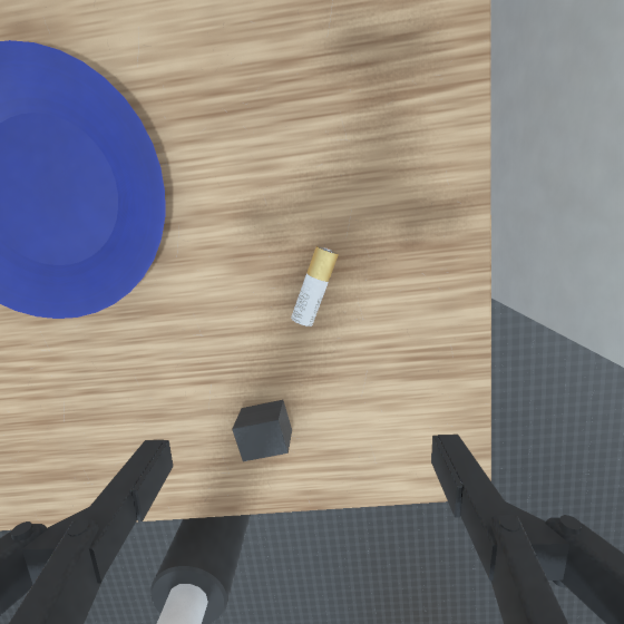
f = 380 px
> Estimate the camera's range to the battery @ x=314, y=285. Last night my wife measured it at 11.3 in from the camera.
11.3 in
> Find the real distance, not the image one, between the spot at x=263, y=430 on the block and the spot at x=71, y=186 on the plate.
approx. 9.5 in
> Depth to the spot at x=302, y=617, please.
approx. 56.8 in
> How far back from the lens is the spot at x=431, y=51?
approx. 10.2 in
